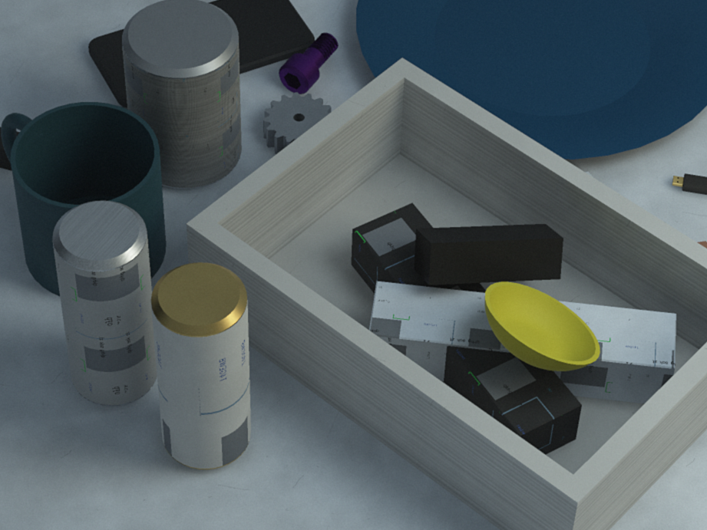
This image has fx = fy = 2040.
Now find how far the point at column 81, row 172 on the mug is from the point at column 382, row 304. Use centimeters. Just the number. 22.8
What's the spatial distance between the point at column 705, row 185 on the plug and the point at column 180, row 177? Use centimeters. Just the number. 34.9
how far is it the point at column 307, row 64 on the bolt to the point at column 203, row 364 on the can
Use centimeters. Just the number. 34
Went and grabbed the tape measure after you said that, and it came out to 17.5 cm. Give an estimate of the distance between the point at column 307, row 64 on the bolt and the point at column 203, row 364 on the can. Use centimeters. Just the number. 17.5
